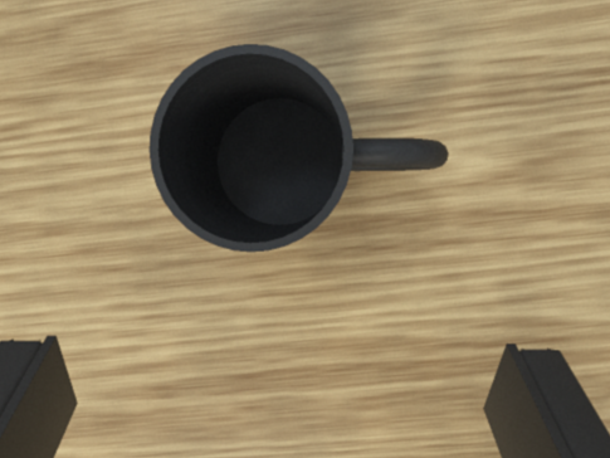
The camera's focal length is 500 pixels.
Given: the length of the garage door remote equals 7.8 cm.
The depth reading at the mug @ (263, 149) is 24 cm.
